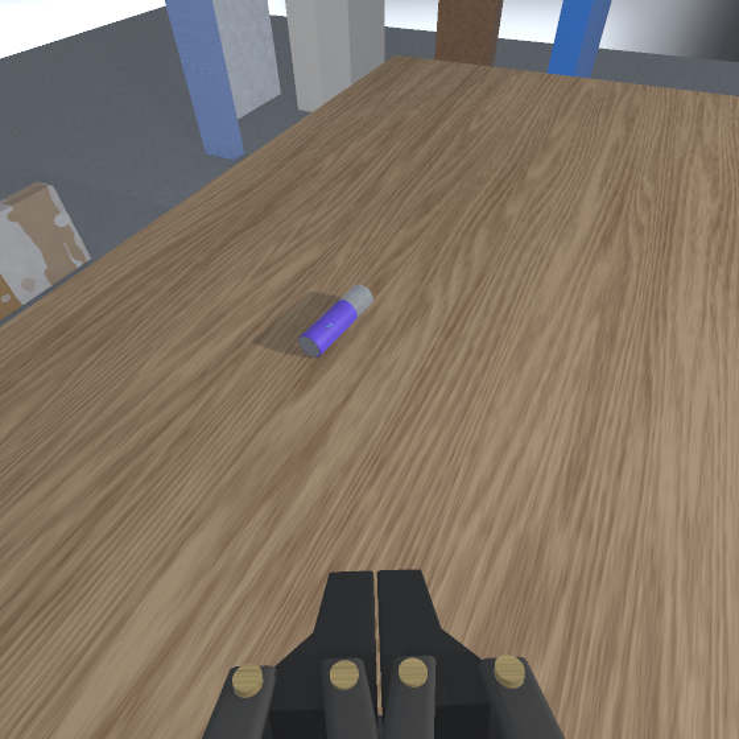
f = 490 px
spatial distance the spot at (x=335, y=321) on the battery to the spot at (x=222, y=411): 7.3 cm
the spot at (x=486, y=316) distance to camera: 27.4 cm
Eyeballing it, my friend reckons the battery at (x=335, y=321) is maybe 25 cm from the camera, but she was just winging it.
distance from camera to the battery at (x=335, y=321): 25.5 cm
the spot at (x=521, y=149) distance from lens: 41.7 cm
